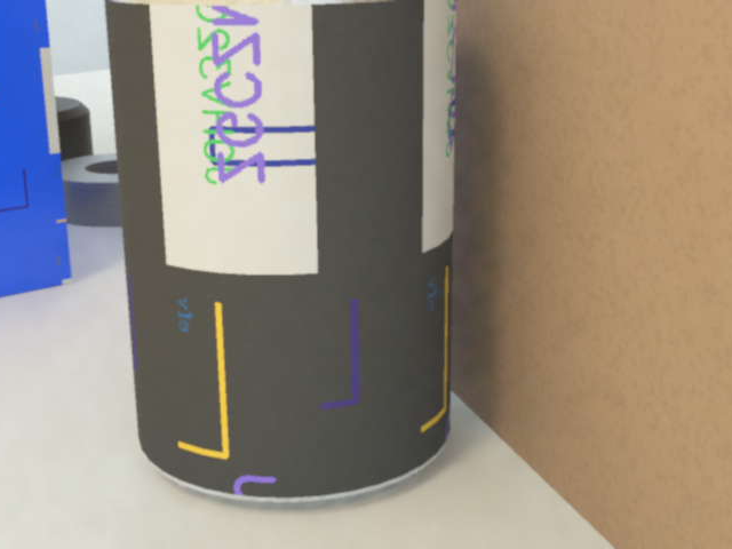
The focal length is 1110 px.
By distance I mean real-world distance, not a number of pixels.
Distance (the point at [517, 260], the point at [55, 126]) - 19 cm
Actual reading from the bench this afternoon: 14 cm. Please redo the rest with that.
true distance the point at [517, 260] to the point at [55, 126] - 14 cm
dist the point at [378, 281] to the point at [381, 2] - 4 cm
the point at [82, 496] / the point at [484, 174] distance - 8.6 cm
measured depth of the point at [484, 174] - 19.3 cm
